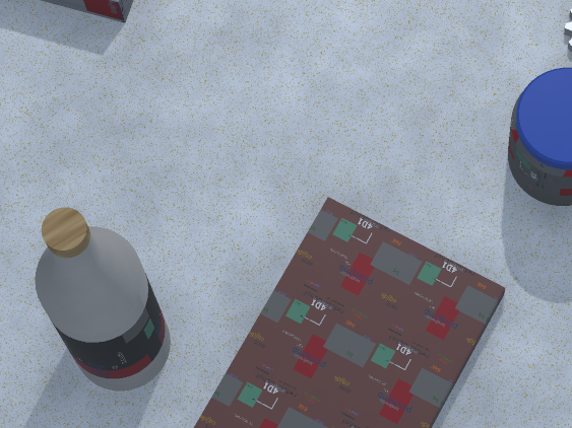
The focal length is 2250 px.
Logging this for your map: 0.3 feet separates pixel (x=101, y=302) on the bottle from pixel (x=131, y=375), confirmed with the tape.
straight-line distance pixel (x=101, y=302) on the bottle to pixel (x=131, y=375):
0.3 feet
